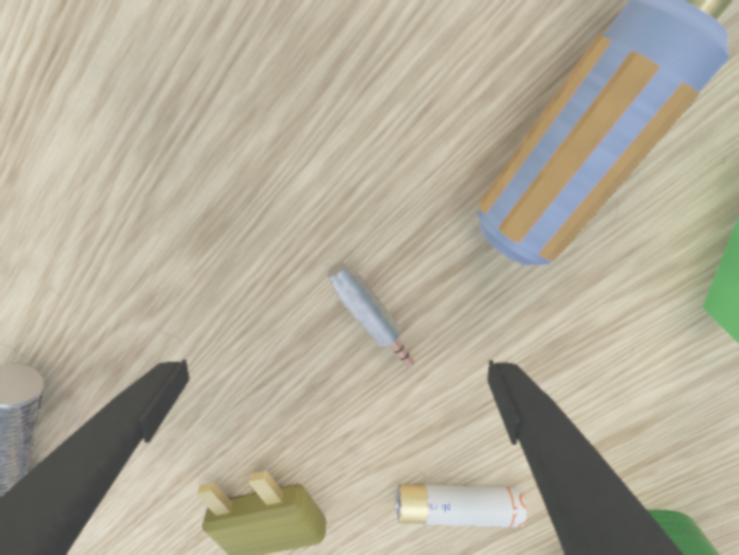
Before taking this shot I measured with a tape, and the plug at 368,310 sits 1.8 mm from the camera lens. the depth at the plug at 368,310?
Roughly 127 mm. The 1.8 mm figure must have the wrong number or unit.
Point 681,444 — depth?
approx. 179 mm
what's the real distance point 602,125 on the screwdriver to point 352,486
approx. 162 mm
